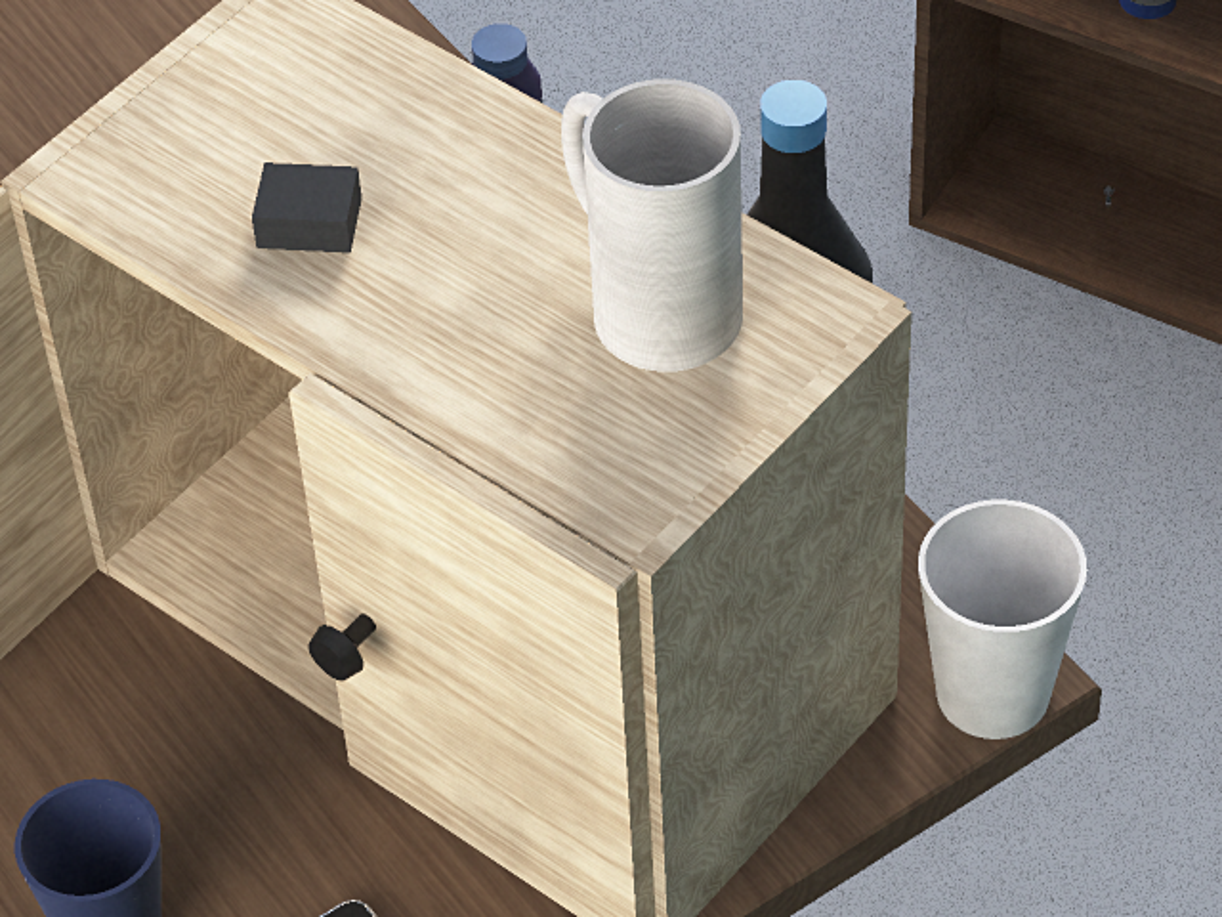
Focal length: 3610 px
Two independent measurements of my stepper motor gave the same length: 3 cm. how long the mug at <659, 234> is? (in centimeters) 13 cm
